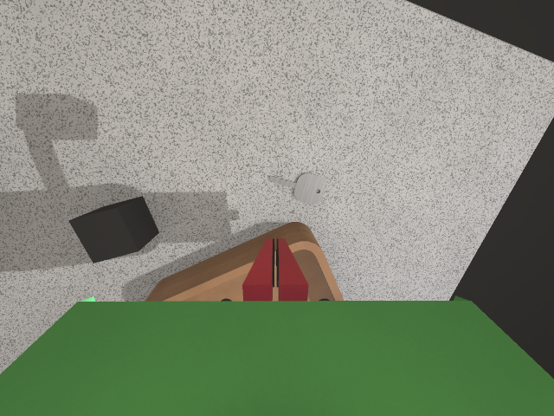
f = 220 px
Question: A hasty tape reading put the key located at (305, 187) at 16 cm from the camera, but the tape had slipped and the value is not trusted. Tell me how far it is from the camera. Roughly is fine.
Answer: ~21 cm.

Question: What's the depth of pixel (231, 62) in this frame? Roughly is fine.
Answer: ~18 cm.

